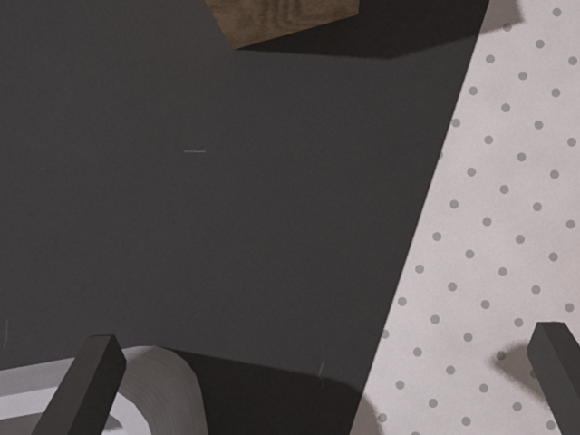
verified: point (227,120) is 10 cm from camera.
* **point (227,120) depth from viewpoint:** 10 cm.
